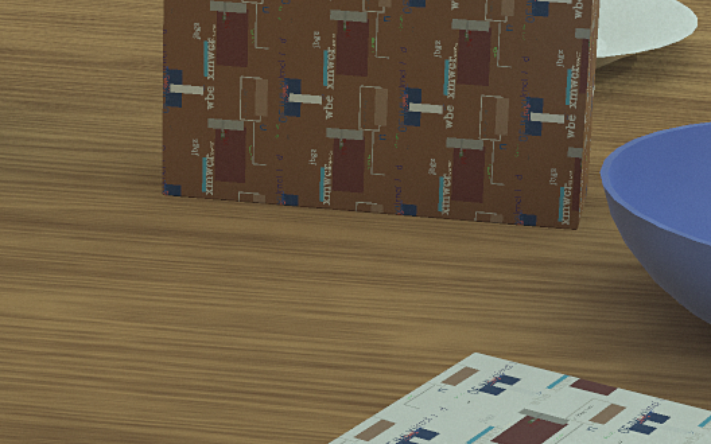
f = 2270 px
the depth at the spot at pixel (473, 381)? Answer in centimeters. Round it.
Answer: 74
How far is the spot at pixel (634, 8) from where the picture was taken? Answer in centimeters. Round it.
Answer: 129
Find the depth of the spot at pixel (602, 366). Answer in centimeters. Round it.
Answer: 81
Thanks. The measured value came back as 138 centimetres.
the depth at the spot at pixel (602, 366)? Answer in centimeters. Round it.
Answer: 138
